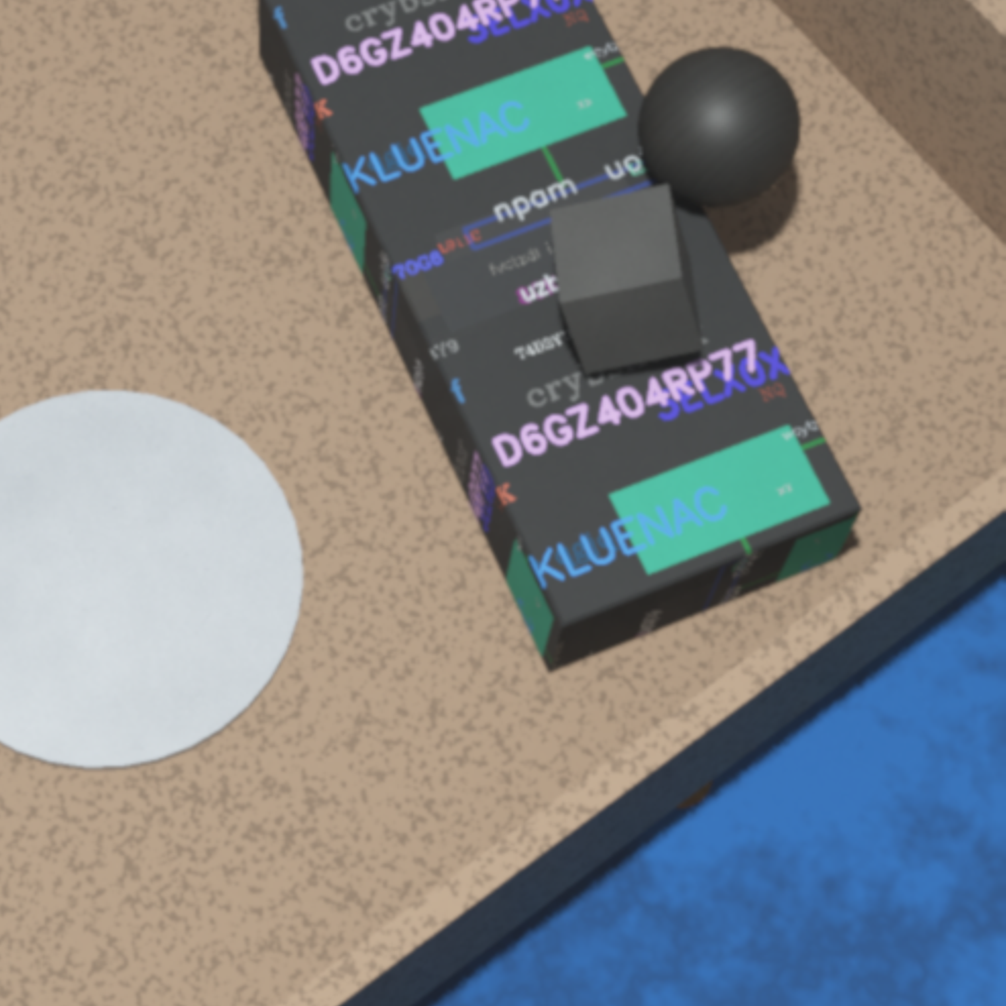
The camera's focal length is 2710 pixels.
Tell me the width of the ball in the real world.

roughly 39 mm

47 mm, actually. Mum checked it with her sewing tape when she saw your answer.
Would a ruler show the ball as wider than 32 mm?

yes

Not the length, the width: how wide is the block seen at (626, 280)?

roughly 37 mm

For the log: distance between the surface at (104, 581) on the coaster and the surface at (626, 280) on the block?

roughly 186 mm

